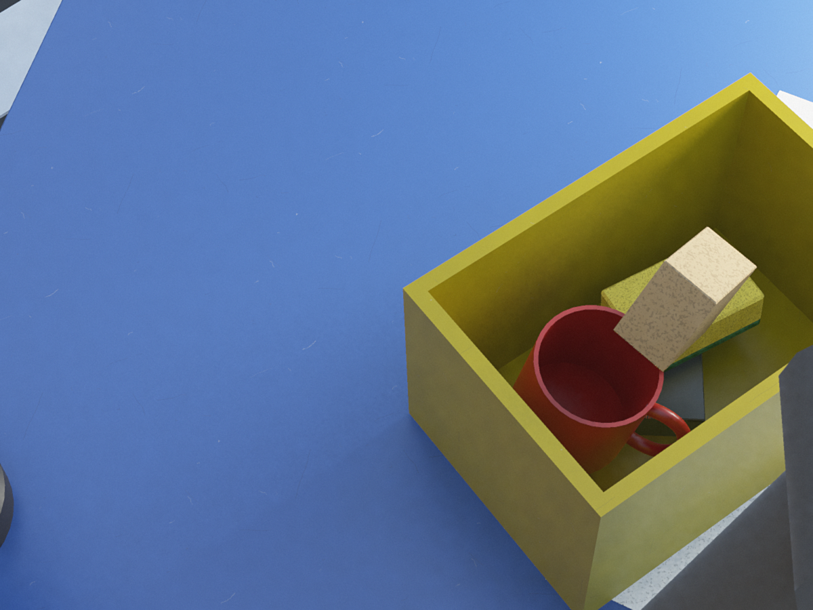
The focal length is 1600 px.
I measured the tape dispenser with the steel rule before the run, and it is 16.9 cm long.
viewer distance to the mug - 113.6 cm
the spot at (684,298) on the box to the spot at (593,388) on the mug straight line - 14.9 cm
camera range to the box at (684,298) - 100.8 cm
